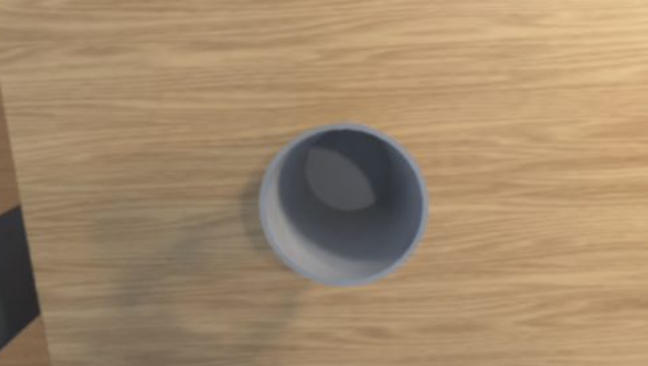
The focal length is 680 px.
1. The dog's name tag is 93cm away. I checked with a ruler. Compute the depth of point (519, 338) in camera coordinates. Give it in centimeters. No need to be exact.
47
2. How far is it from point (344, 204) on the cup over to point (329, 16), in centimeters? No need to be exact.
12
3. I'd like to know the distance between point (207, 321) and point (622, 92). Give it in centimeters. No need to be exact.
32
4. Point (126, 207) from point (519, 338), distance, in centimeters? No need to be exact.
28
